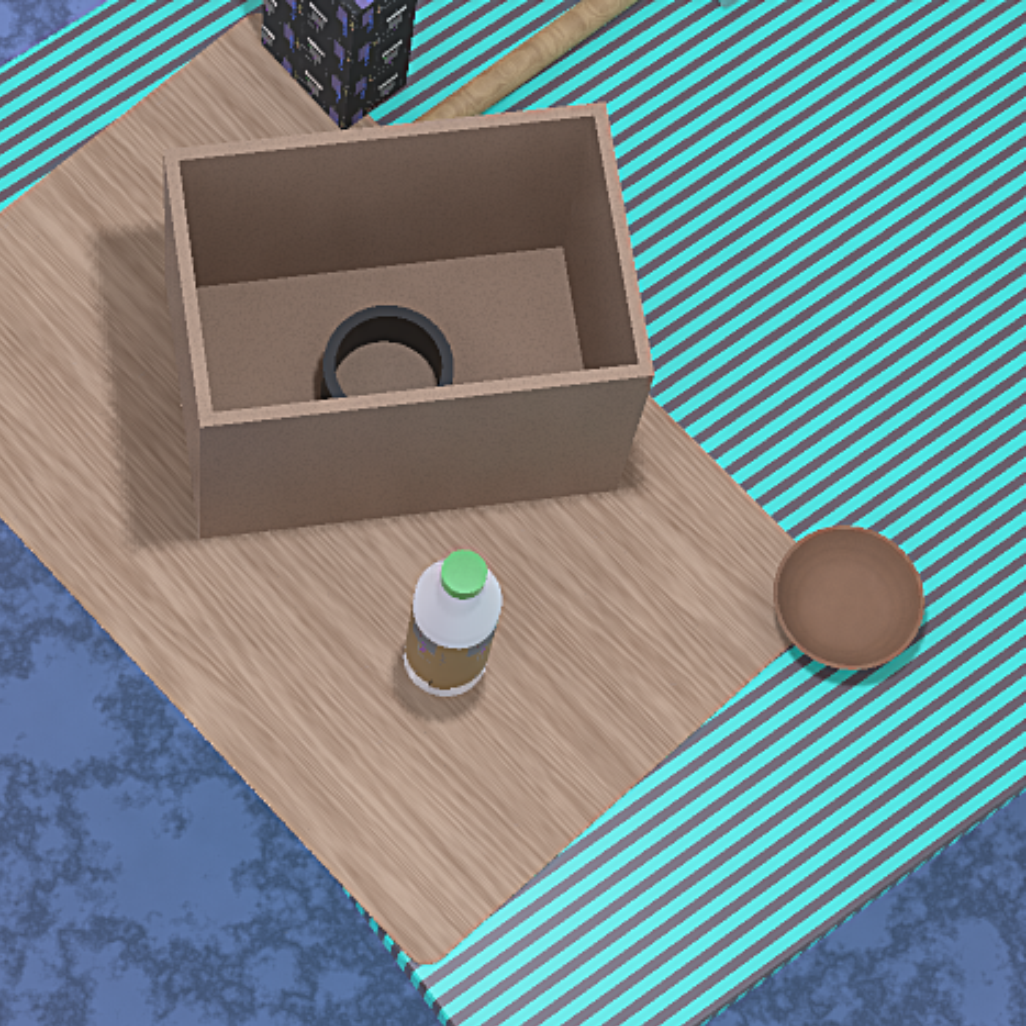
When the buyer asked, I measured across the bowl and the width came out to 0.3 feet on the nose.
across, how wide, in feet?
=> 0.3 feet
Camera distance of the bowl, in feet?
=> Roughly 7.2 feet
